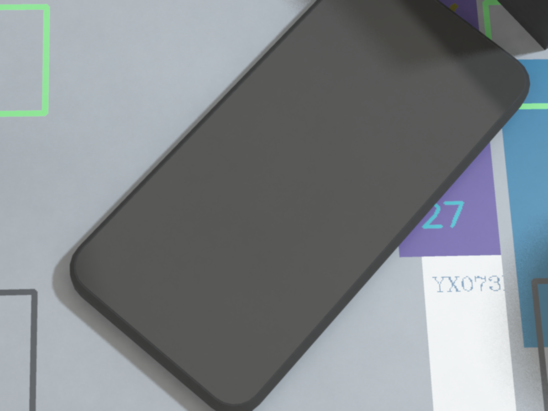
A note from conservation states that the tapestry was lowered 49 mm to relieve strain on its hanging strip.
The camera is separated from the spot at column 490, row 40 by 506 mm.
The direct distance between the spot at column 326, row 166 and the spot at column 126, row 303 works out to 77 mm.
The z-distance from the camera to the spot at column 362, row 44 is 502 mm.
